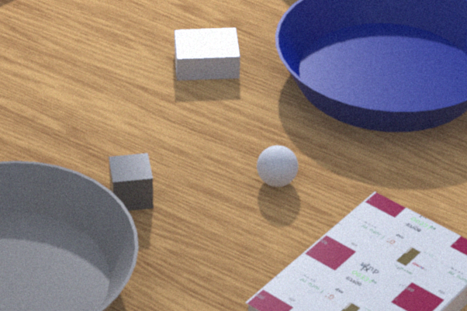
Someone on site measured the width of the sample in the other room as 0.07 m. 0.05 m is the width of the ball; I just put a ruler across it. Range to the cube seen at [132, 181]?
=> The depth is 1.81 m.
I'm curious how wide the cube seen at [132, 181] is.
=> 0.05 m
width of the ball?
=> 0.05 m
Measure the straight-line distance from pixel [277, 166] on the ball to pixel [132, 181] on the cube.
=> I get 0.18 m.
